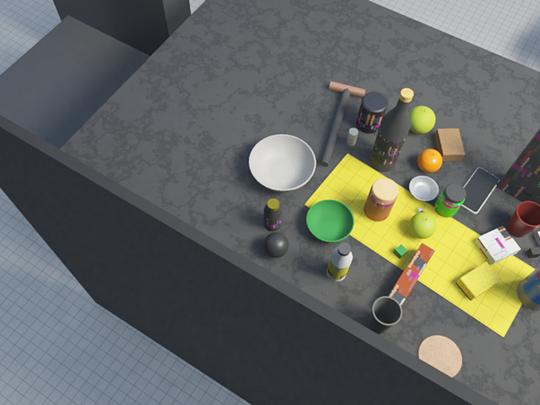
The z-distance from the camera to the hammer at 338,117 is 1.61 metres.
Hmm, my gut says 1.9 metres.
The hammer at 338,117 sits 1.61 metres from the camera.
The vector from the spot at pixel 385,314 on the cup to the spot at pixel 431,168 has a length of 0.45 metres.
